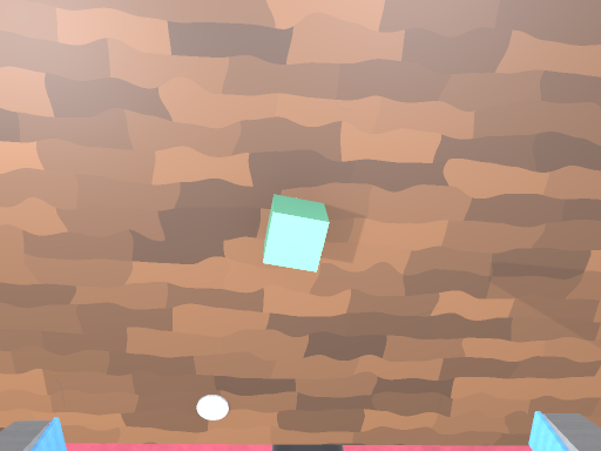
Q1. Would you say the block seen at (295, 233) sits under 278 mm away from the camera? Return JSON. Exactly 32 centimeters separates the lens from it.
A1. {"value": false}

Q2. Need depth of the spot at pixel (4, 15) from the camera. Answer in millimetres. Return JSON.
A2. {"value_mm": 295}

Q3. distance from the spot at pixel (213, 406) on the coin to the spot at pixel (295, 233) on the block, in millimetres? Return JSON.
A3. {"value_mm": 227}

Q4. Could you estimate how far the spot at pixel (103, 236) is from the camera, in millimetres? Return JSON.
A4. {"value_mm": 360}

